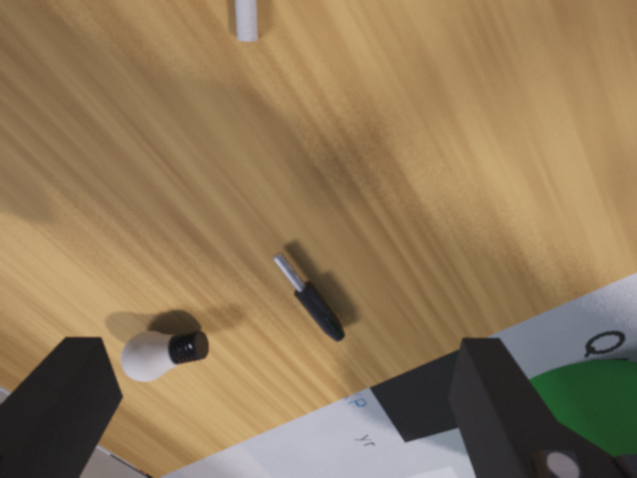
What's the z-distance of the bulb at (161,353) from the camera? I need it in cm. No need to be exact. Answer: about 15 centimeters
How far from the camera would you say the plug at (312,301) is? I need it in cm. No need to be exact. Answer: about 15 centimeters
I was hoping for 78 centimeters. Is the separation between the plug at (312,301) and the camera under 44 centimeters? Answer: yes
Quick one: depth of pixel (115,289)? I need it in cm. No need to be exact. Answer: about 16 centimeters
